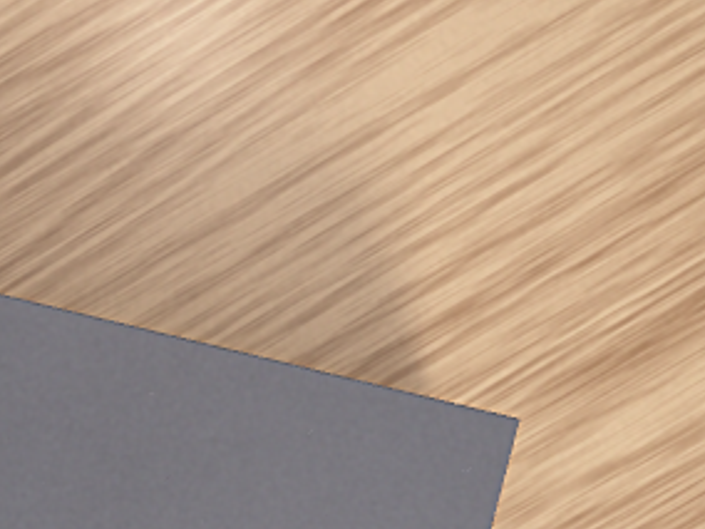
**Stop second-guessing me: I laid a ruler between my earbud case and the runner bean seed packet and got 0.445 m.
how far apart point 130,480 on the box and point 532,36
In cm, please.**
Estimated: 27.5 centimetres.

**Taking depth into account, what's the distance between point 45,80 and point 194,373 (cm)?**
Somewhere around 17.6 centimetres.

